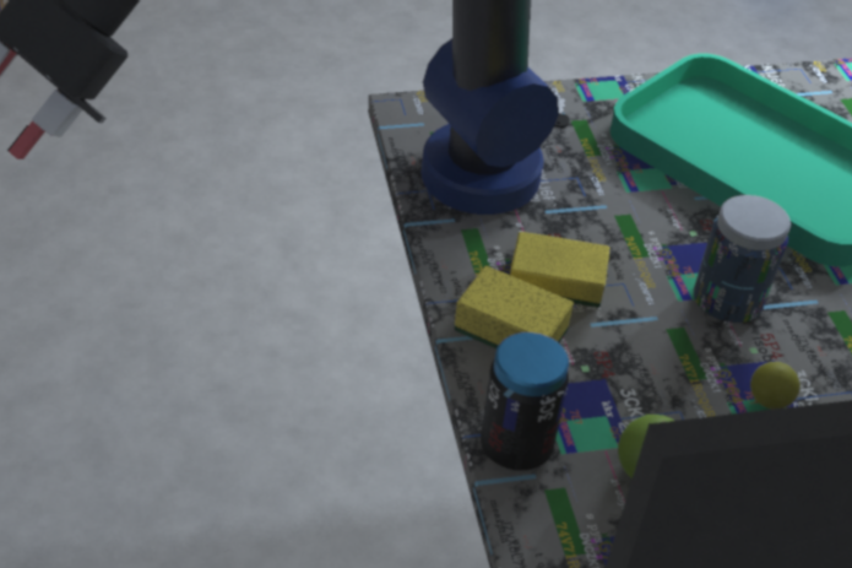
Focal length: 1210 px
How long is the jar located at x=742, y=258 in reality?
Roughly 12.2 cm at its longest.
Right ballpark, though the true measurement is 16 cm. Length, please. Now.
The stated value is 16 cm.
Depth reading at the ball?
It's 141.2 cm away.
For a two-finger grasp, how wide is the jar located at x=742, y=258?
8.7 cm
